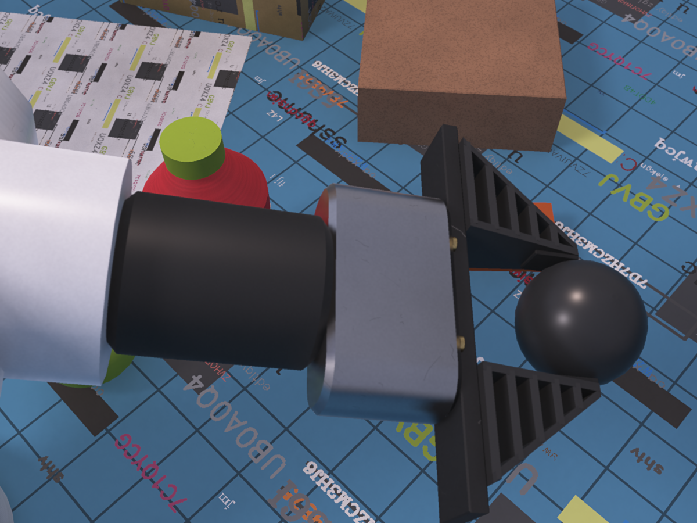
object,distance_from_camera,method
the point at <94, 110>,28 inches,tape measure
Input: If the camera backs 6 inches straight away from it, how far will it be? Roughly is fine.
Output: 34 inches
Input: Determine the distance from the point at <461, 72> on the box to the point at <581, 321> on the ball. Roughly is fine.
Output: ~16 inches
